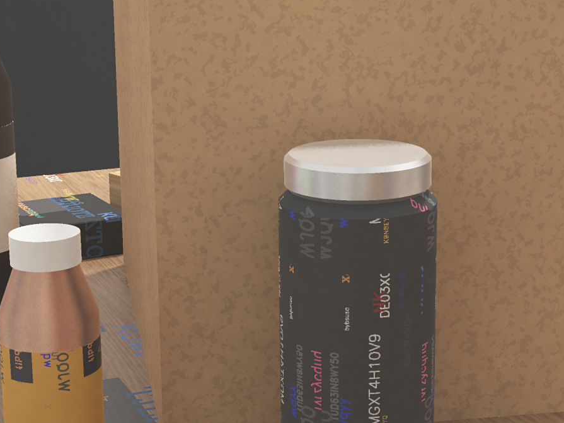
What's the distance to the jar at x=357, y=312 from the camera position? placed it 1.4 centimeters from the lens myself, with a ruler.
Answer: I think there's been a mix-up: it looks like 55.6 centimeters, not 1.4 centimeters.
